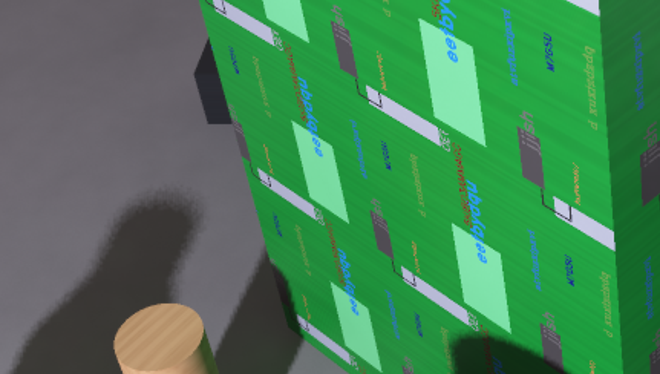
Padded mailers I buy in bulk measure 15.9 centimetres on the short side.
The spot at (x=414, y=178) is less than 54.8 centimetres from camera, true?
yes
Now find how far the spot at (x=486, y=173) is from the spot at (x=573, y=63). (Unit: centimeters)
About 6.8 centimetres, straight-line.
